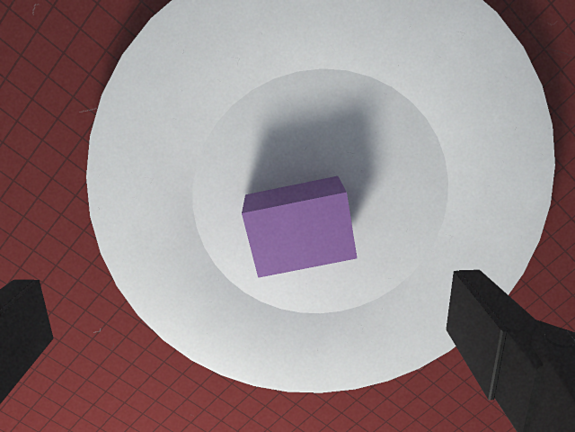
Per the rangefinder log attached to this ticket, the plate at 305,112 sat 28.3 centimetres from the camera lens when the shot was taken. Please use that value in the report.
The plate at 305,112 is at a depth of 28.3 centimetres.
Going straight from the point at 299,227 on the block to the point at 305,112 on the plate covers 7.7 centimetres.
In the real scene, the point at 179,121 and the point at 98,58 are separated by 6.3 centimetres, point to point.
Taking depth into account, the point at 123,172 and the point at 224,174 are 6.6 centimetres apart.
